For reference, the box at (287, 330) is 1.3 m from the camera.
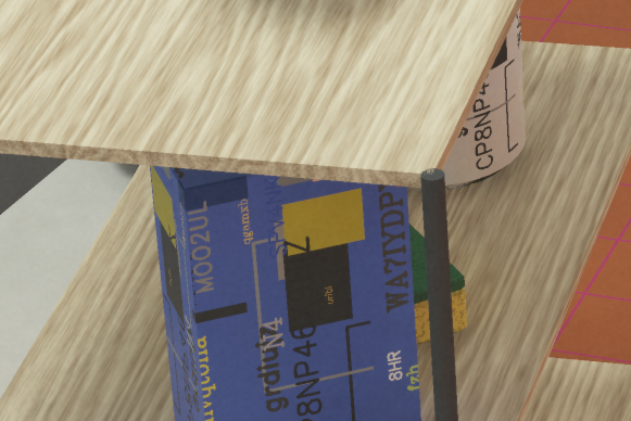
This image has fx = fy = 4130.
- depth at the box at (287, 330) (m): 1.3
